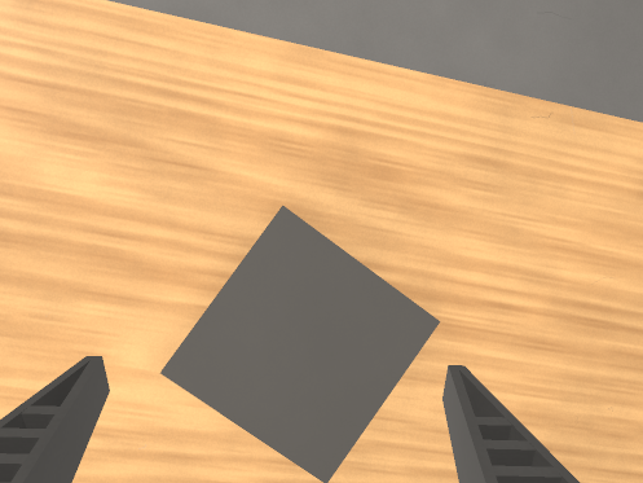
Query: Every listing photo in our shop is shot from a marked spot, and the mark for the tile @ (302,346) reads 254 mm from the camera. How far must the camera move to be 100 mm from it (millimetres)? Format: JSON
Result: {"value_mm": 154}
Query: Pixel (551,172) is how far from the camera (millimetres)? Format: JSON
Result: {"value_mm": 274}
